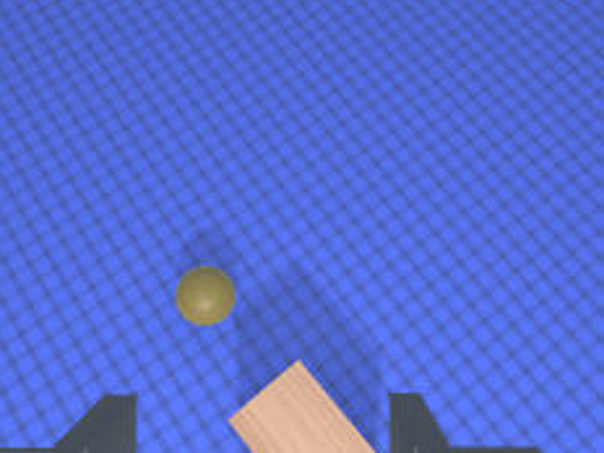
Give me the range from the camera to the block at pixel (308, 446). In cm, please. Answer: 37.1 centimeters.
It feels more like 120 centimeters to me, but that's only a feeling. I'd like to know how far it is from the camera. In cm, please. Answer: 37.1 centimeters.
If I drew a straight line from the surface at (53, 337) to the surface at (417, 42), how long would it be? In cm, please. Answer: 38.4 centimeters.
